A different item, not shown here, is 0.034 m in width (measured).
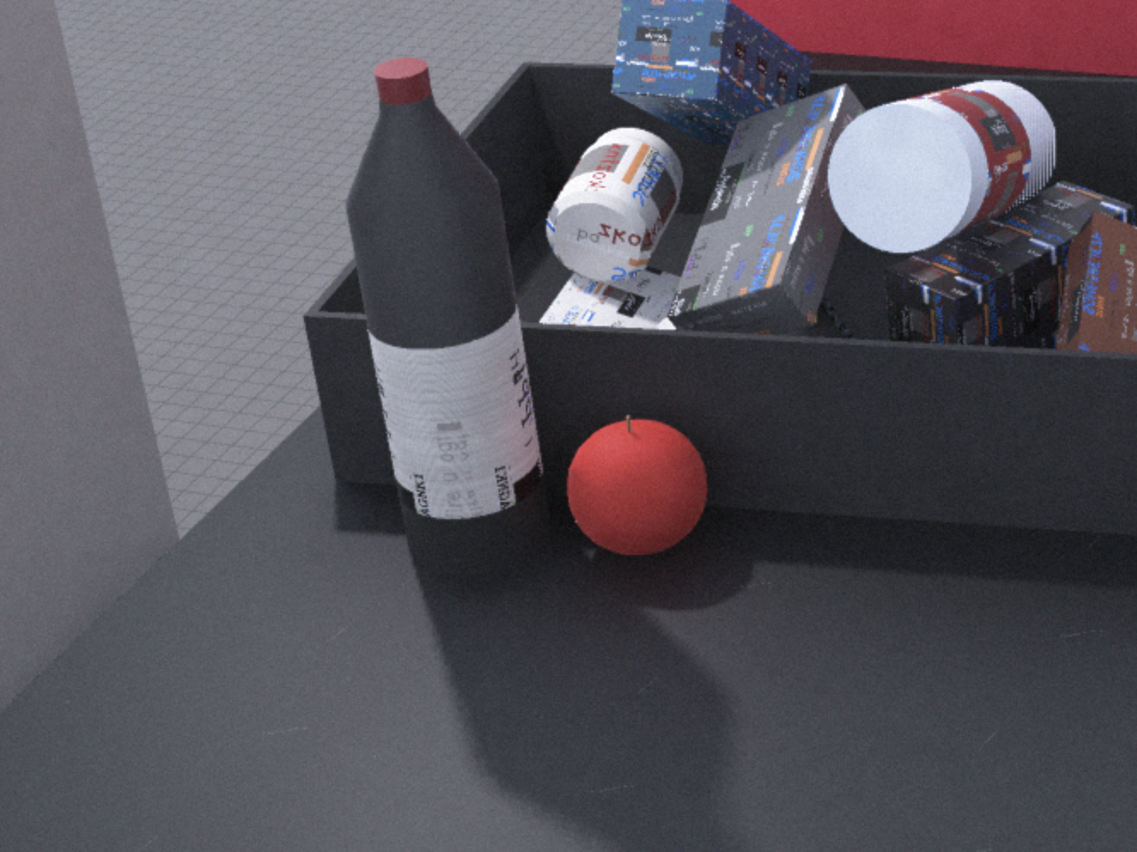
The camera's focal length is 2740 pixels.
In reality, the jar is 0.07 m wide.
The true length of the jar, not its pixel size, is 0.11 m.
